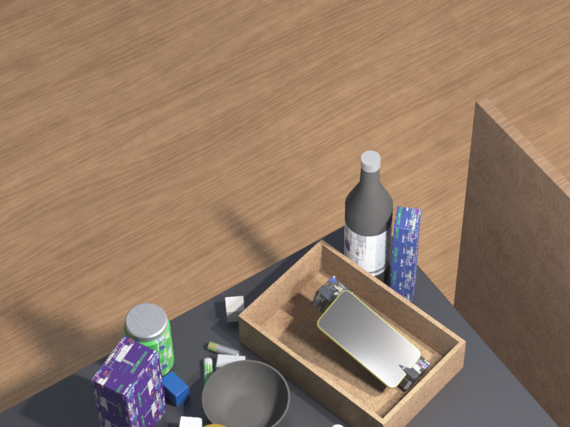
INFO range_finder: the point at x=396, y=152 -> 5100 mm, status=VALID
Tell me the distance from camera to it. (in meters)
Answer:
5.1 m
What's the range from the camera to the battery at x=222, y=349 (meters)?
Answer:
about 3.35 m
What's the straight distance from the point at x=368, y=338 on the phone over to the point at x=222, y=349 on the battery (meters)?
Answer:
about 0.29 m
